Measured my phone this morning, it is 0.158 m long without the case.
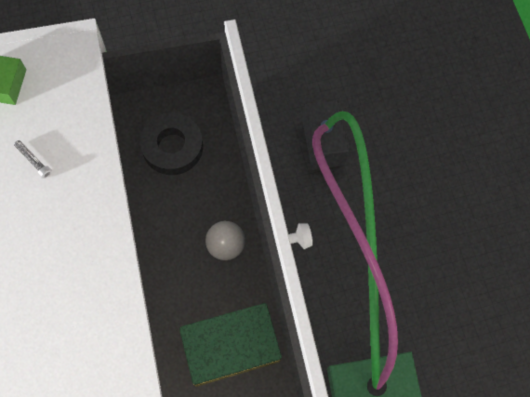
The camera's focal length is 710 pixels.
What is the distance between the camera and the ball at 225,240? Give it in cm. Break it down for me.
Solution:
Physical size ≈ 4.1 cm
Edge pixels: (205, 240), (245, 240)
Apparent size = 245 - 205 = 40 px
Depth = focal length * physical size / apparent size = 710 * 4.1 / 40 = 72.8 cm
